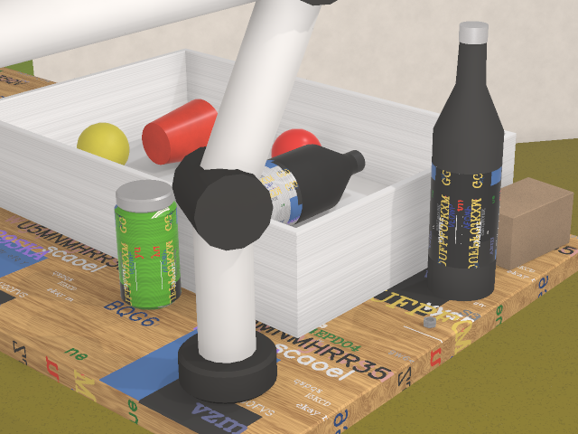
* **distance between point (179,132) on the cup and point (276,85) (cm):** 63
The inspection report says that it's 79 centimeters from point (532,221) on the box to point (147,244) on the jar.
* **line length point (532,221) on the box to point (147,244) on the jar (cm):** 79
